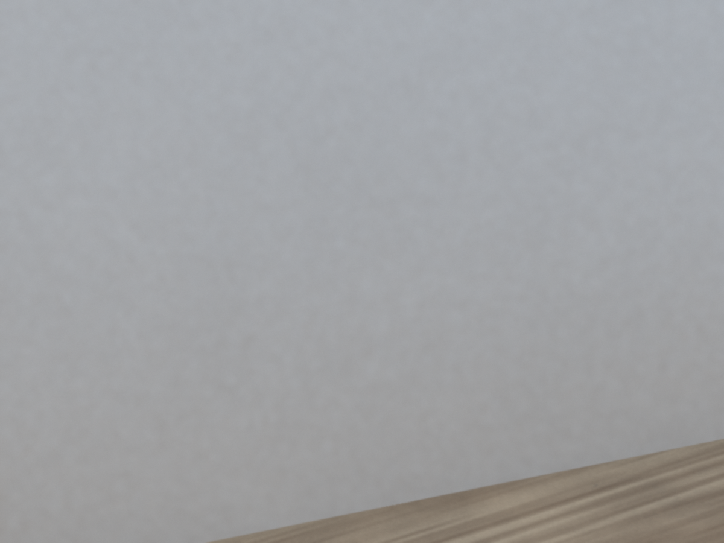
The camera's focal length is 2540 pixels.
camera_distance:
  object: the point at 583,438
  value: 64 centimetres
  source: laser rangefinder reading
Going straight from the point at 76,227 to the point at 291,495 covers 9 centimetres.
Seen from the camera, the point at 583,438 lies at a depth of 64 centimetres.
